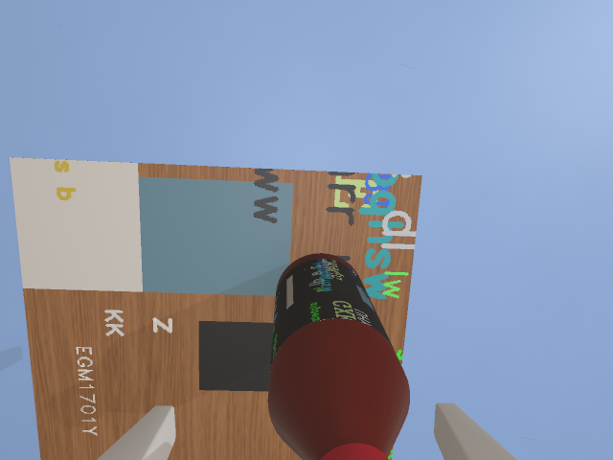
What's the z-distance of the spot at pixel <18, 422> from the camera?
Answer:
0.36 m
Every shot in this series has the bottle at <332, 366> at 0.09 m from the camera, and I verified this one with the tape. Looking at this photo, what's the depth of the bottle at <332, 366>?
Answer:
0.09 m
